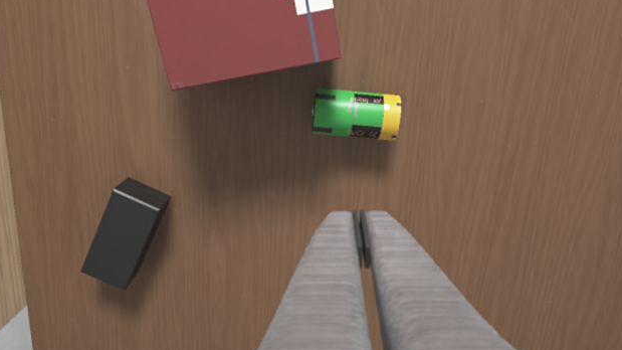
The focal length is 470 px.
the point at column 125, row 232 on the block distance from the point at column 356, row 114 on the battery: 0.195 m
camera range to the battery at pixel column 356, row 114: 0.33 m
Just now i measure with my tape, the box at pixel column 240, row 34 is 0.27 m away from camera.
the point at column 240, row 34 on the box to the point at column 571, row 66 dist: 0.25 m
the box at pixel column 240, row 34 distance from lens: 0.27 m
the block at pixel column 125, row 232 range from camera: 0.358 m
